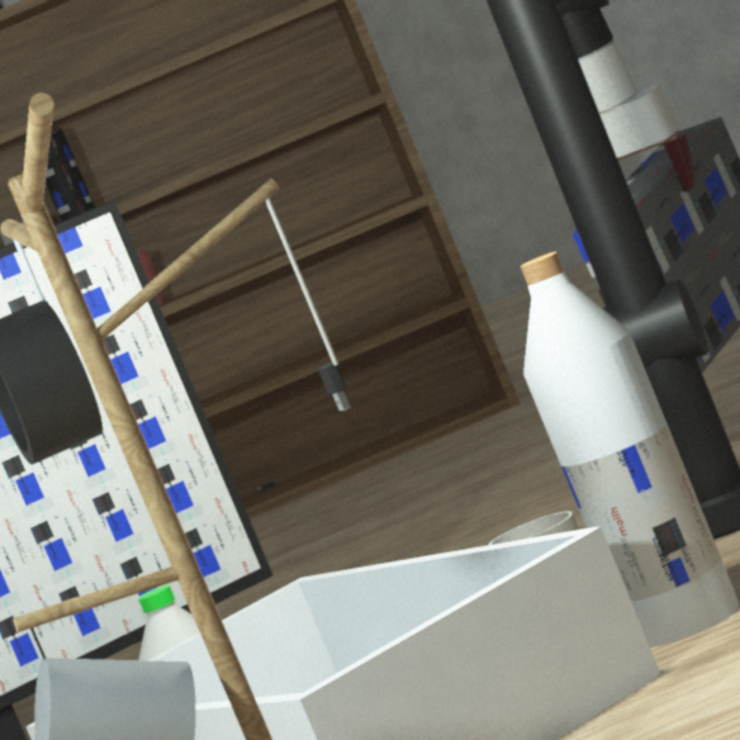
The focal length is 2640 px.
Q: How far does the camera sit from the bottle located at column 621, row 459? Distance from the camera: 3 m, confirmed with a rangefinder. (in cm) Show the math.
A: Distance = 300.0 cm (from the question)
So the depth is 300.0 cm.
